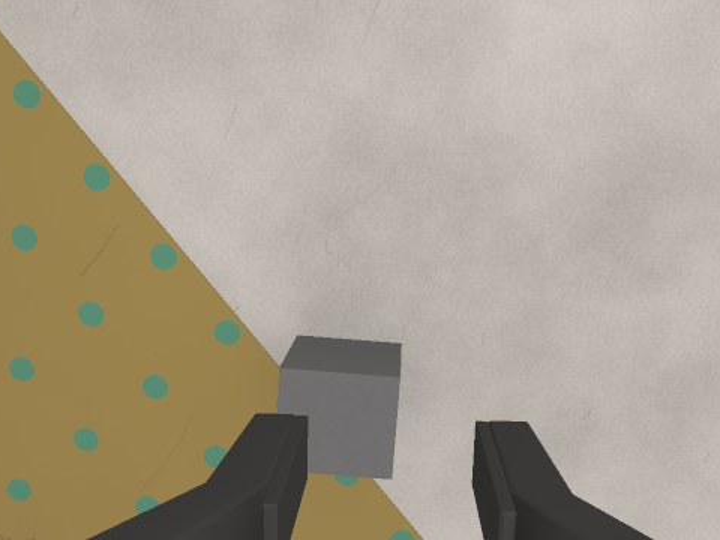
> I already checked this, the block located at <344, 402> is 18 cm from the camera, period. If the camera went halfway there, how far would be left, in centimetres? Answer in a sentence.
Going by the figure you gave, it's 9 cm.
